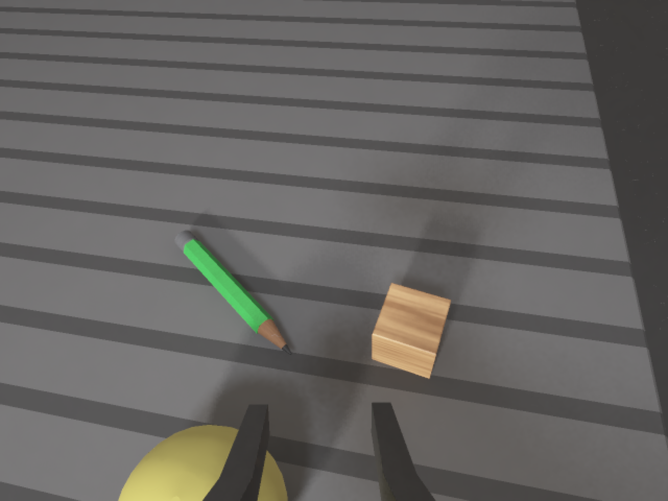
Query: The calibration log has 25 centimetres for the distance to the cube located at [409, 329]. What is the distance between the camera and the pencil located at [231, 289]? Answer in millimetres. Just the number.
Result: 300
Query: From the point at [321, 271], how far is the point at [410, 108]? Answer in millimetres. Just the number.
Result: 192
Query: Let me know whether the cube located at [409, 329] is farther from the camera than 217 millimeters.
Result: Yep.
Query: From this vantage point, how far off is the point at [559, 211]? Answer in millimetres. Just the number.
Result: 335
